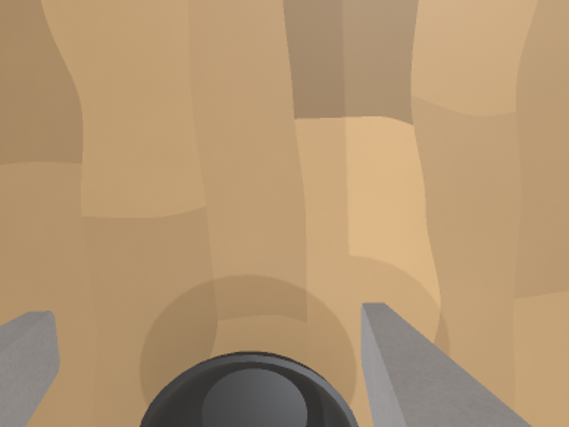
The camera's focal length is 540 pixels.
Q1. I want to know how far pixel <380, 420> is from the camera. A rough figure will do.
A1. Roughly 9 centimeters.

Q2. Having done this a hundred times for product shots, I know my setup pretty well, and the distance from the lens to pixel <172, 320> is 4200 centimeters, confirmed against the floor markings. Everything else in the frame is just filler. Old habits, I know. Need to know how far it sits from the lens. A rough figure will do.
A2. About 25 centimeters, going by the photo. Is 4200 centimeters a typo?

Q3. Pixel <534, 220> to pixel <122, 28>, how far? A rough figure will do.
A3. Roughly 19 centimeters.

